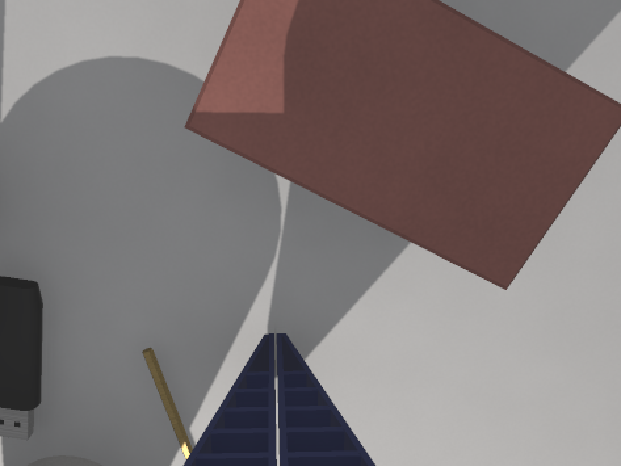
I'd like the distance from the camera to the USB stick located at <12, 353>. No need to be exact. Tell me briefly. 15 cm.
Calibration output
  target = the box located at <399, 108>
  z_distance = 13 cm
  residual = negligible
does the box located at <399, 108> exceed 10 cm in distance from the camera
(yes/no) yes
